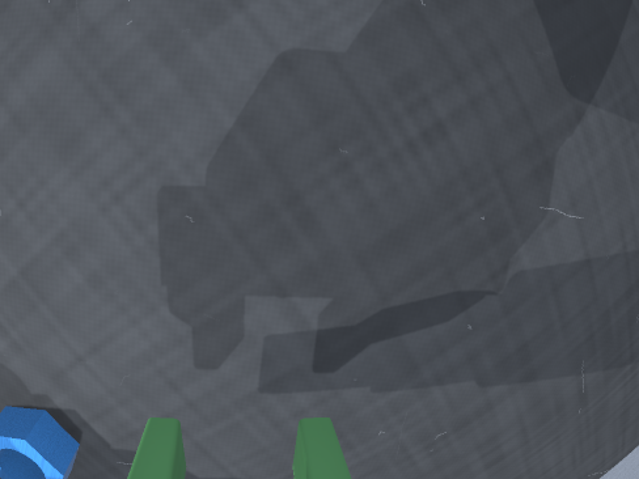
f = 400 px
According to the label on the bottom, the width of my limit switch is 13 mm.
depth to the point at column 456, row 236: 109 mm
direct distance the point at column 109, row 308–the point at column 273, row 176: 59 mm
